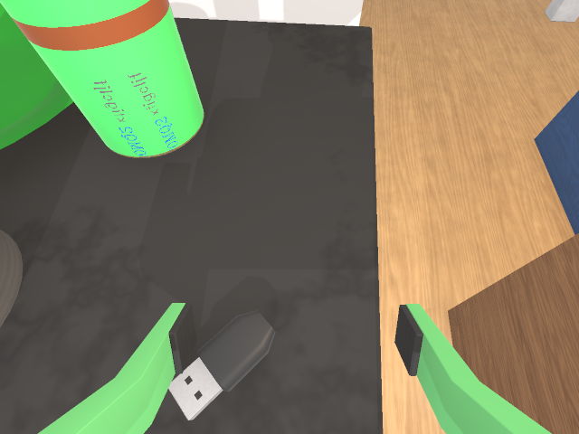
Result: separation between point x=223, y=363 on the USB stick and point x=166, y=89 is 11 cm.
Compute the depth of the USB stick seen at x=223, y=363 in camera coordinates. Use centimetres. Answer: 9.1 cm
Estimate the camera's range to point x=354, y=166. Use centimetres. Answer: 14.5 cm
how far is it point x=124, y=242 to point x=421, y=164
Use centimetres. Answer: 108 cm
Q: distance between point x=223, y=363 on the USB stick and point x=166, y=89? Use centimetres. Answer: 11 cm
